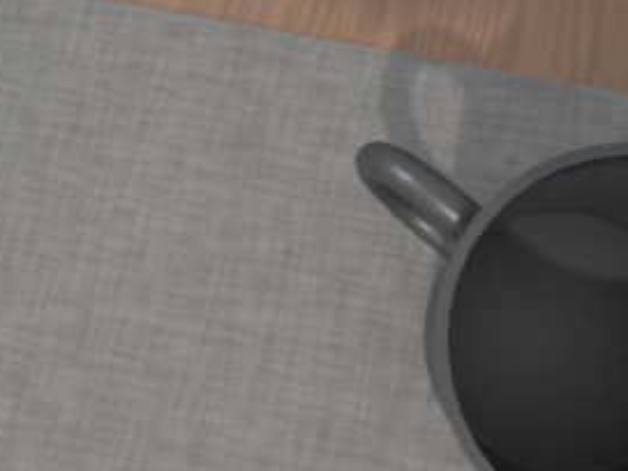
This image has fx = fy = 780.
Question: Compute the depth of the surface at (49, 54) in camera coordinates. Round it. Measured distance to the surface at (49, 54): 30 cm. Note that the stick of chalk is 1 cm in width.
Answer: 30 cm.

